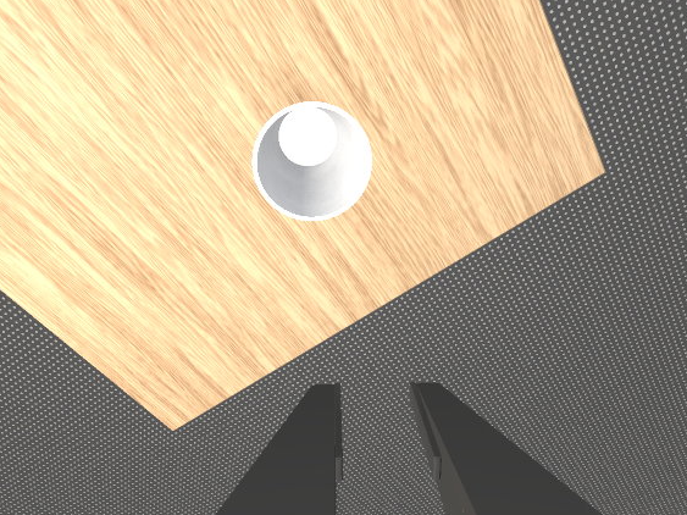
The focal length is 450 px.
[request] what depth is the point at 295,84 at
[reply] 36.6 cm
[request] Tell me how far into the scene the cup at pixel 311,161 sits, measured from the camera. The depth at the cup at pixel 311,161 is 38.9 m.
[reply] About 38.9 cm, going by the photo. Is 38.9 m a typo?
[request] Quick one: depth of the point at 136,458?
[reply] 150.7 cm
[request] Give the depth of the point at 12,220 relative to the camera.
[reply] 38.7 cm
